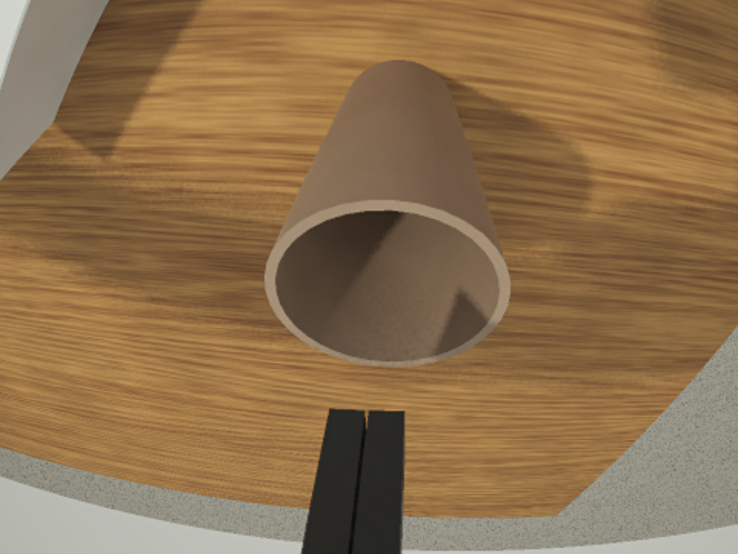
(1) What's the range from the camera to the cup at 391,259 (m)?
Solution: 0.186
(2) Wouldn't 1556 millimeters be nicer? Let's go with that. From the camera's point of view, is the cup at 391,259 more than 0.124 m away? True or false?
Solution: True
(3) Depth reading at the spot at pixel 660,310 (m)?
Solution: 0.295
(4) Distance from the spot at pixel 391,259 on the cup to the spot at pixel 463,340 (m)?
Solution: 0.048
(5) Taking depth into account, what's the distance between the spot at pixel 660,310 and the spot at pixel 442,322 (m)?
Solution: 0.215
